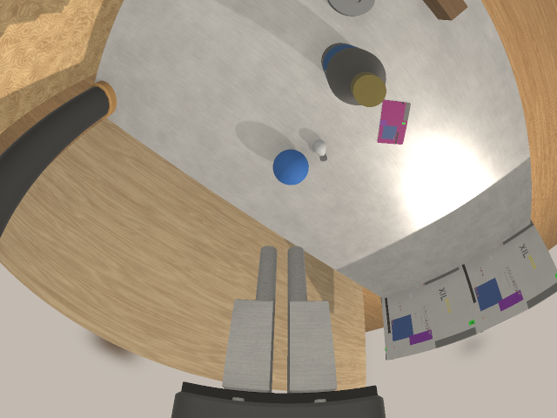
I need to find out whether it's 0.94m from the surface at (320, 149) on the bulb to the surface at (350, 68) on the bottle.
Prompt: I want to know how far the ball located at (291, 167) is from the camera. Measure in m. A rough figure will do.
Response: 0.38

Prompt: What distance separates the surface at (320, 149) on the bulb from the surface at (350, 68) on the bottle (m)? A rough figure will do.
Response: 0.21

